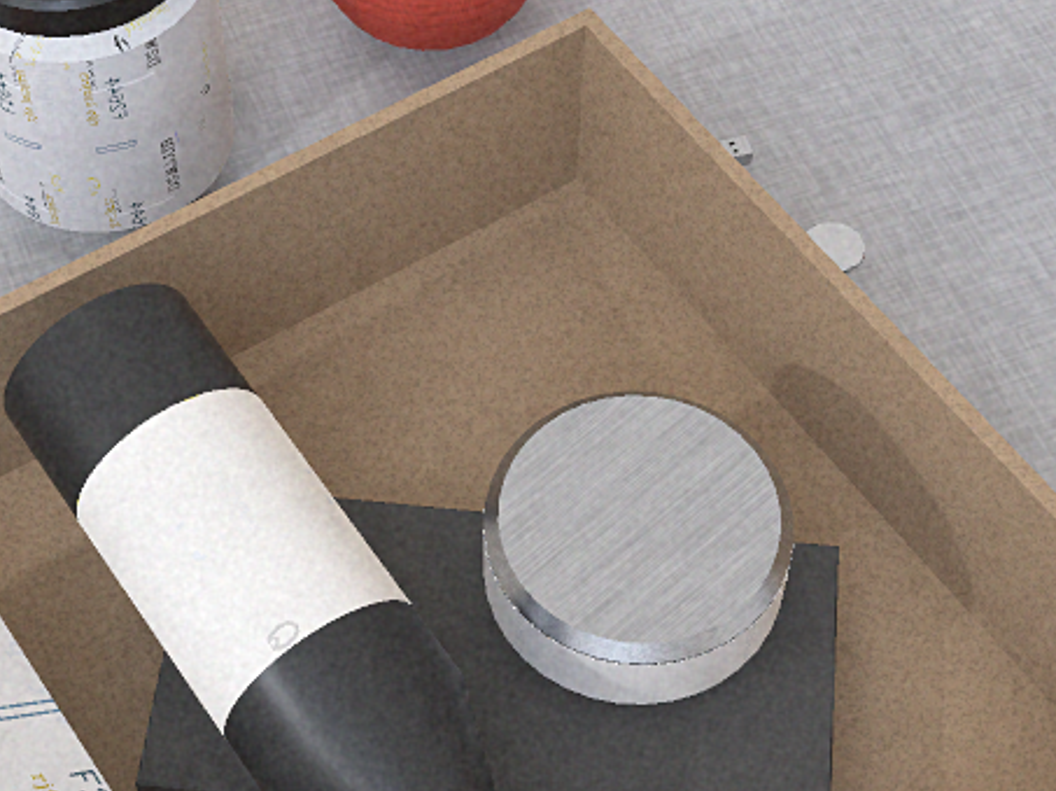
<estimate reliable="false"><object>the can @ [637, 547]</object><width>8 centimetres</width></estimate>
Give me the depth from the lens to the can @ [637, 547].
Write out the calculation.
Actual size: about 8.3 cm
Edge pixels: (483, 548), (791, 548)
Apparent size = 791 - 483 = 308 px
Focal length: about 2300 px
Distance from the camera = focal length * actual size / apparent size = 2300 * 8.3 / 308 = 62.0 cm
